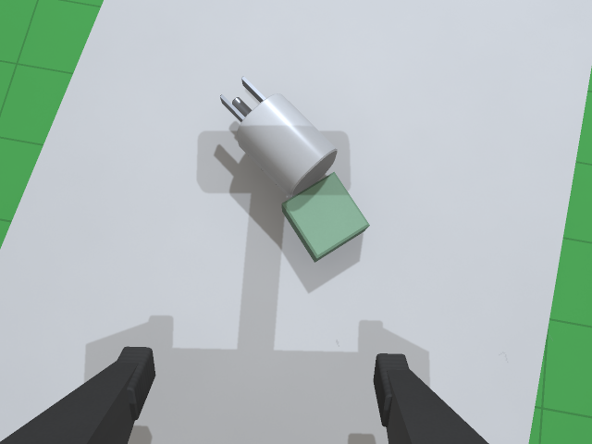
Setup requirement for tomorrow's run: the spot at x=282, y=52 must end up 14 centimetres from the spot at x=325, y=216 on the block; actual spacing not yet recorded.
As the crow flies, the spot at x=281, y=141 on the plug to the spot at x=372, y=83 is 7 centimetres.
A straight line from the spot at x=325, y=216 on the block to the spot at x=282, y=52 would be 9 centimetres long.
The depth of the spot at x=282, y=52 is 23 centimetres.
